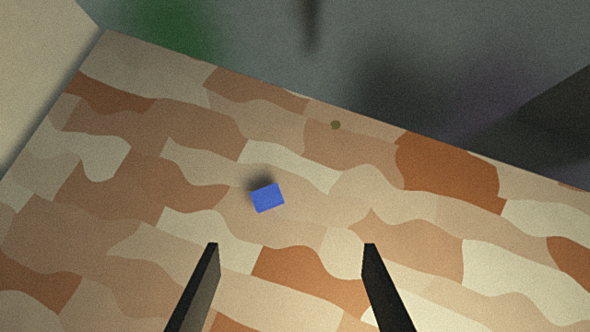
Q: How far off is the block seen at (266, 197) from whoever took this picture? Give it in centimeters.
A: 43.9 centimetres
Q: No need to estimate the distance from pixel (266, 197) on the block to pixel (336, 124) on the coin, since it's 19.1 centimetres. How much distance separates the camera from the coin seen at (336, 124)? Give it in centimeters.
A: 50.9 centimetres
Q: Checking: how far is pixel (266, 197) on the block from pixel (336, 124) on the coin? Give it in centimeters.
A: 19.1 centimetres
